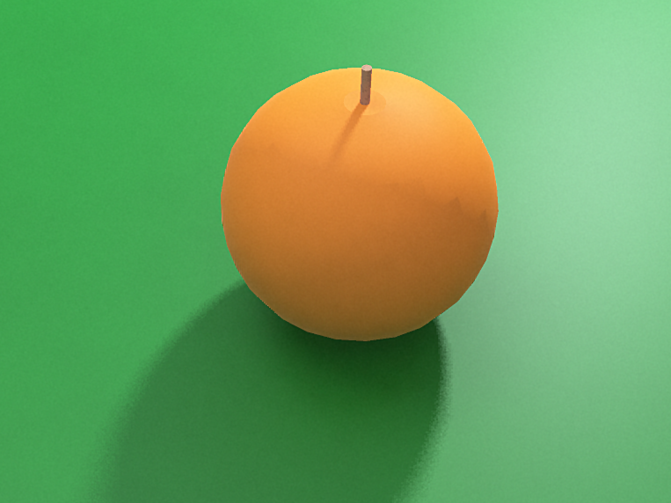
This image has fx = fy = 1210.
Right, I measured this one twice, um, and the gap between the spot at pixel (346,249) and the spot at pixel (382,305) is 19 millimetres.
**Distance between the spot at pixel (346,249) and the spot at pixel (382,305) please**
19 millimetres.

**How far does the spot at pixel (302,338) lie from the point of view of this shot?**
About 338 millimetres.

